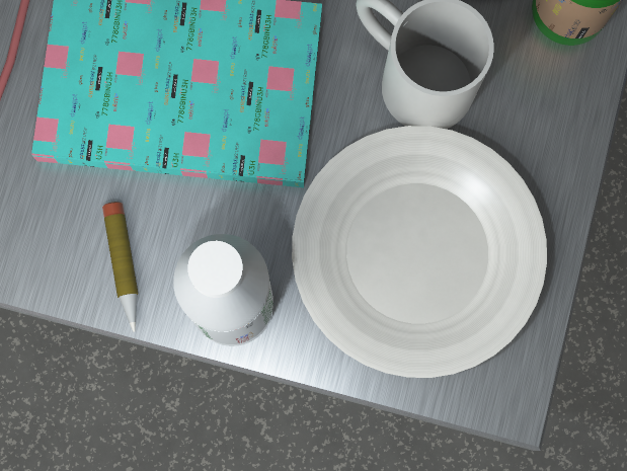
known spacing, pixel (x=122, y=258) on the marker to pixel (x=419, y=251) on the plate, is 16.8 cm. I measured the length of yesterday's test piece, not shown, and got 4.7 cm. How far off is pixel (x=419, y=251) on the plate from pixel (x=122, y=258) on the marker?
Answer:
I'll go with the given 16.8 cm.
